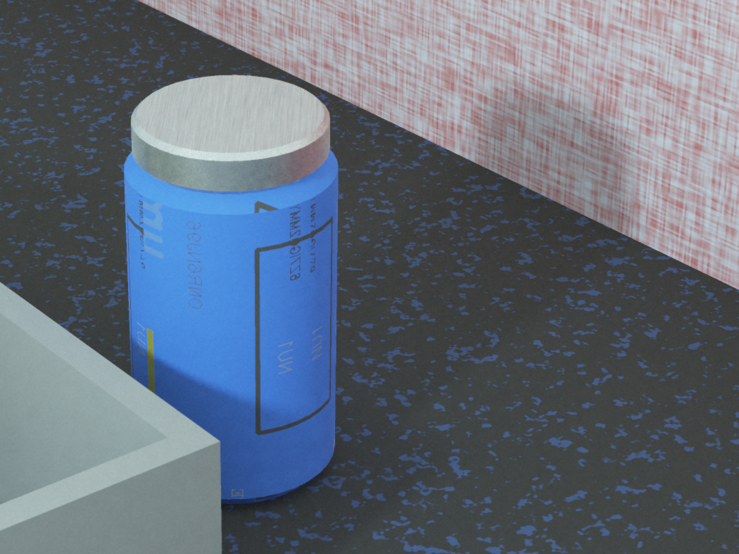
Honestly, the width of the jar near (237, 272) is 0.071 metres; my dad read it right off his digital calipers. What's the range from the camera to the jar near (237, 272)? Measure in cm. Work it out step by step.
Real size = 7.1 cm (from the question)
Opposite edges: (128, 289), (336, 289)
Apparent size = 336 − 128 = 208 px
Focal length ≈ 2330 px
Distance from the camera = focal length × real size ÷ apparent size = 2330 × 7.1 ÷ 208 = 79.5 cm
